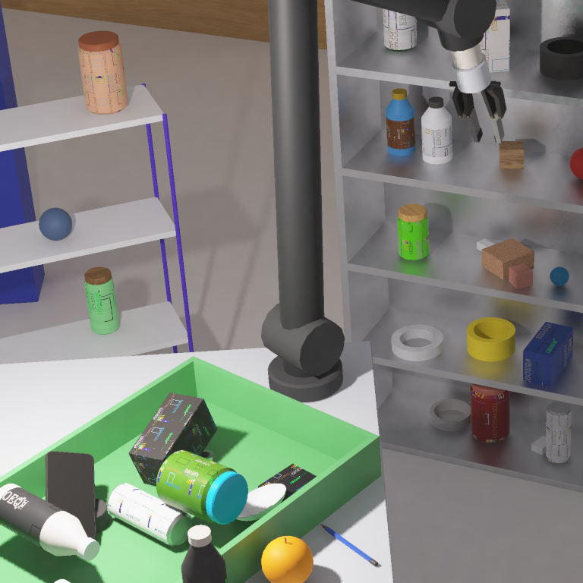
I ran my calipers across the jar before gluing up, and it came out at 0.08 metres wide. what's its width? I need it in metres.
0.08 metres.

